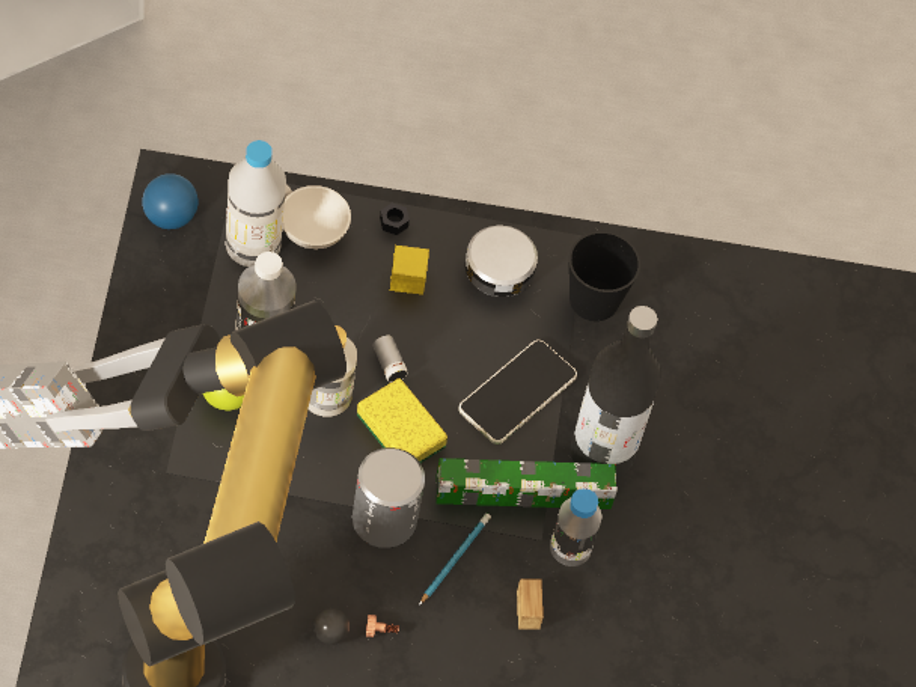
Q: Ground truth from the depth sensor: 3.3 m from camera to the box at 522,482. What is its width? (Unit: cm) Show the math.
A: Depth ≈ 330.0 cm (from the question)
Endpoints: (525, 505), (526, 461)
Span in pixels = √((526 − 525)² + (505 − 461)²) = 44 px
Focal length ≈ 2690 px
Real span = depth × span in pixels / focal length = 330.0 × 44 / 2690 = 5.4 cm
